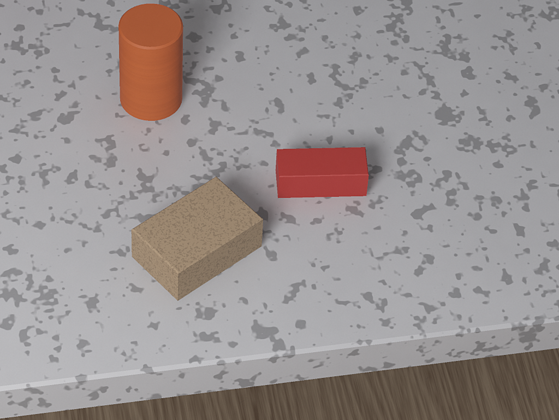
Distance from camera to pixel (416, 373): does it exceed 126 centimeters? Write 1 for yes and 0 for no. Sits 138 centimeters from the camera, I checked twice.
1
